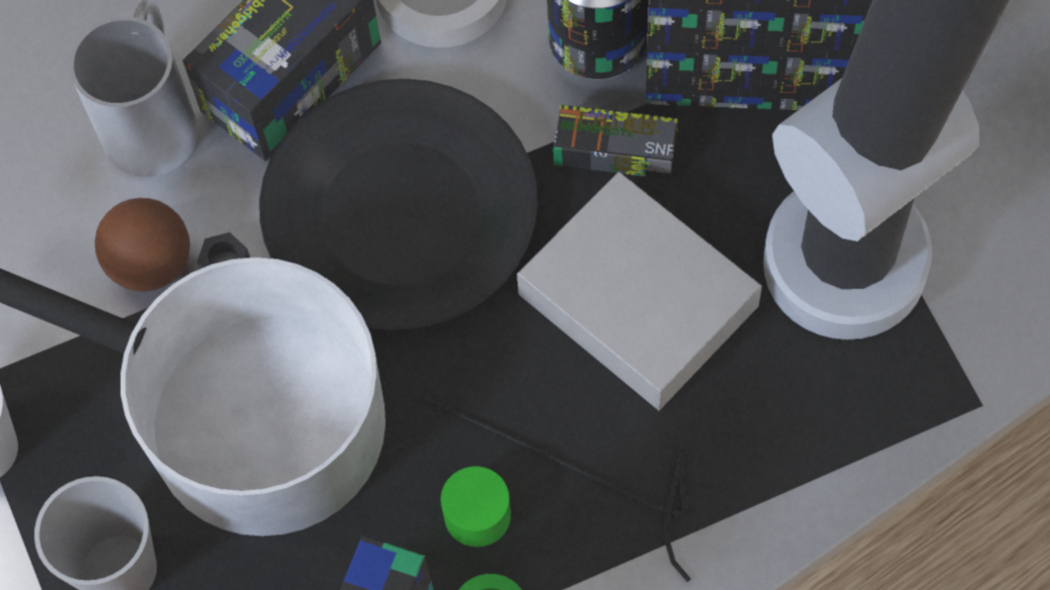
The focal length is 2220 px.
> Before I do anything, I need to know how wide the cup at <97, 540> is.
0.09 m
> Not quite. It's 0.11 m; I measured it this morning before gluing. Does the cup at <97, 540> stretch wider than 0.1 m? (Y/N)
Y
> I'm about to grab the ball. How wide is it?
0.08 m
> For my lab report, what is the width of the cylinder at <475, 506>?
0.06 m
